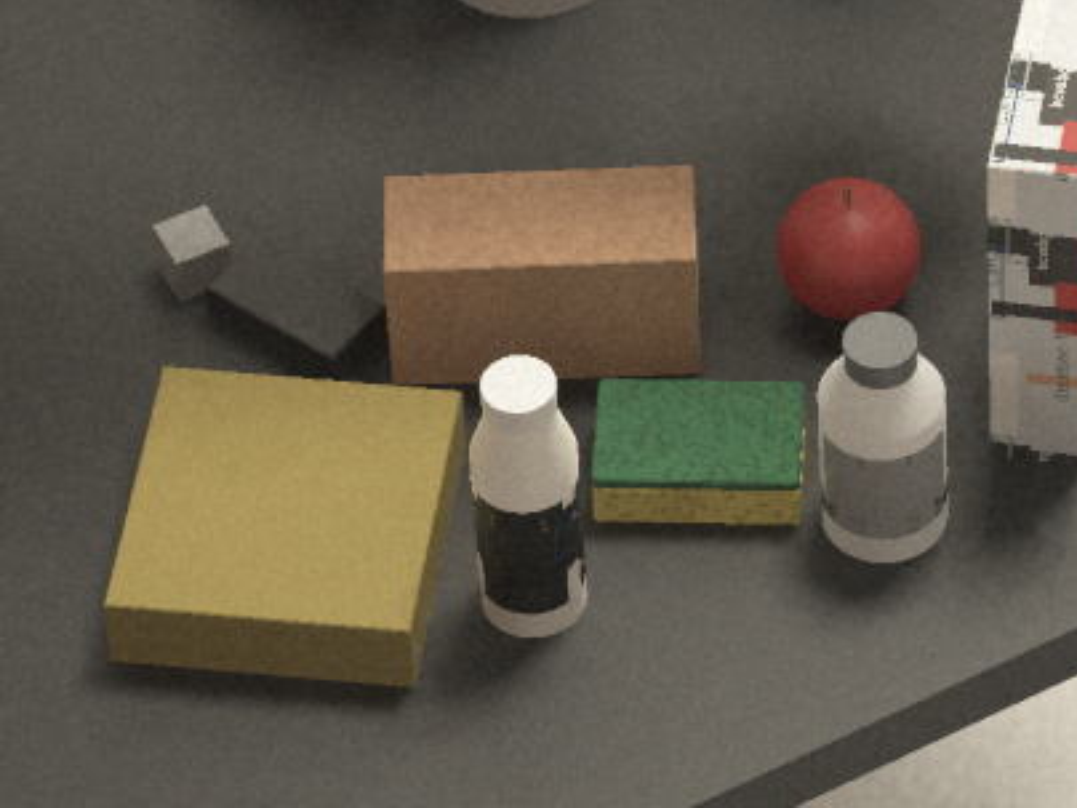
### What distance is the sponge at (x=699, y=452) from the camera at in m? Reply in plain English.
Roughly 3.33 m.

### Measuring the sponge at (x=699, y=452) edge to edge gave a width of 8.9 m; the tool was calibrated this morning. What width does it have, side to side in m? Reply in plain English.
Roughly 0.06 m. The 8.9 m figure must have the wrong number or unit.

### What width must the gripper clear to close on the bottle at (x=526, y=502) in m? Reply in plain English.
Roughly 0.04 m.

